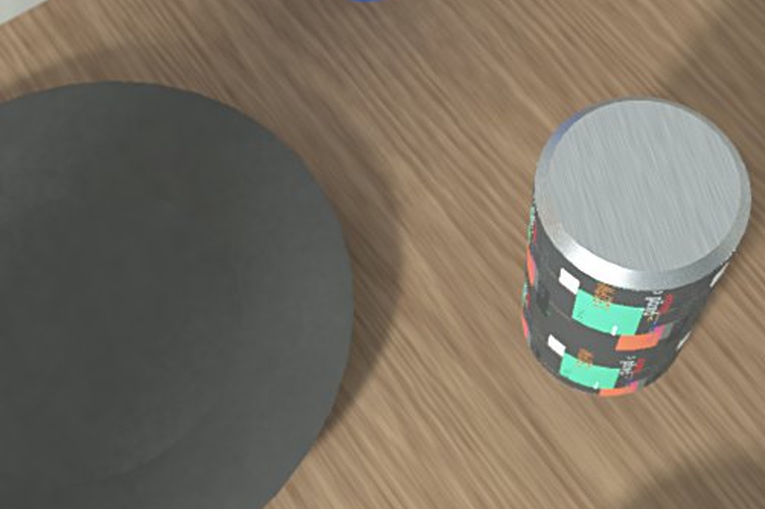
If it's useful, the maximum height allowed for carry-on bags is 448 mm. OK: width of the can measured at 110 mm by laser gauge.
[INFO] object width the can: 110 mm
